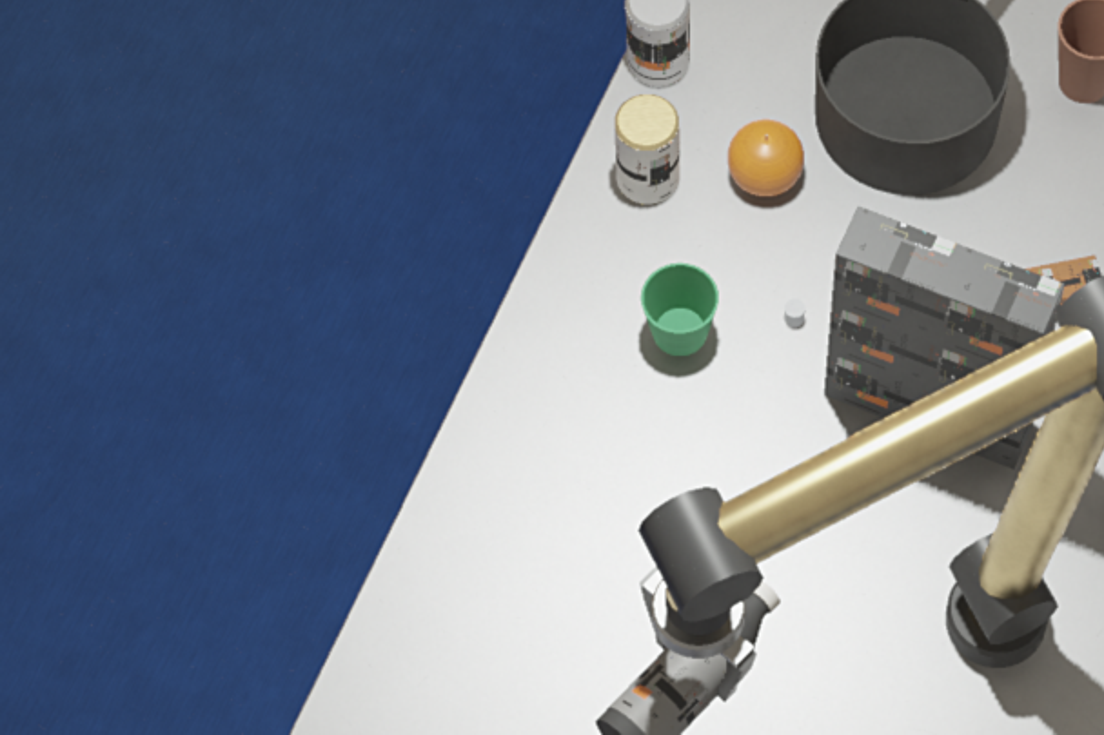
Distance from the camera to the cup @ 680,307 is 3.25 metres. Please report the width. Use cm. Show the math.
Depth = 325.0 cm, as given
Opposite edges: (643, 309), (716, 309)
Span in the image = 716 − 643 = 73 px
Focal length ≈ 3220 px
True span = depth × span in the image / focal length = 325.0 × 73 / 3220 = 7.4 cm
